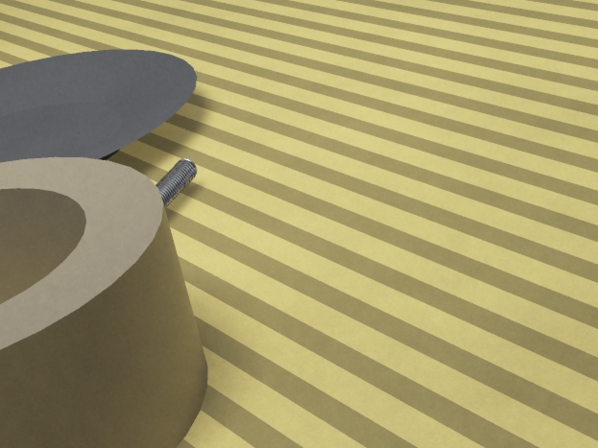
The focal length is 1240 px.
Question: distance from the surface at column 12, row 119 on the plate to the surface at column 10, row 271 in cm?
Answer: About 19 cm.

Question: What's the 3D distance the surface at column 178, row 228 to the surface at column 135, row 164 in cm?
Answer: About 7 cm.

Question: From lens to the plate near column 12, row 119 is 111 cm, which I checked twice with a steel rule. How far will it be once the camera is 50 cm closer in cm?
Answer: 61 cm.

